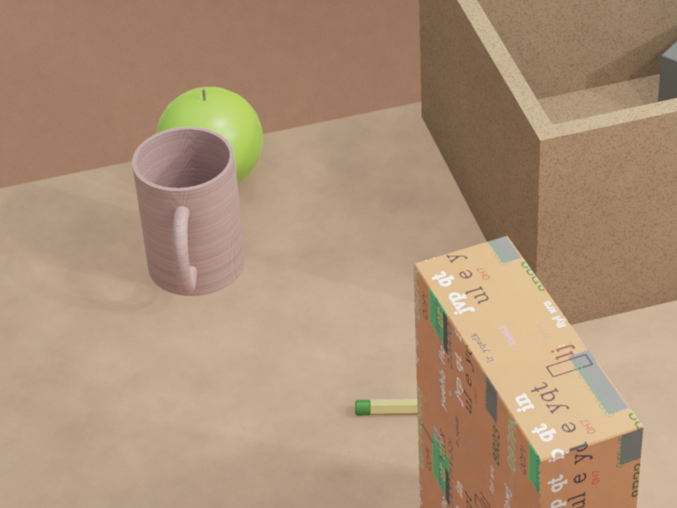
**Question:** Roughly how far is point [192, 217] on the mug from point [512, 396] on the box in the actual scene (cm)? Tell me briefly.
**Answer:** roughly 39.5 cm

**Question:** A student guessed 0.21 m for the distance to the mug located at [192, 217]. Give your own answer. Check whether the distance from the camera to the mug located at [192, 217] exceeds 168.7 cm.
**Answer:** no

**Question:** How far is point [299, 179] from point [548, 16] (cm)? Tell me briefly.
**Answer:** Roughly 22.8 cm.

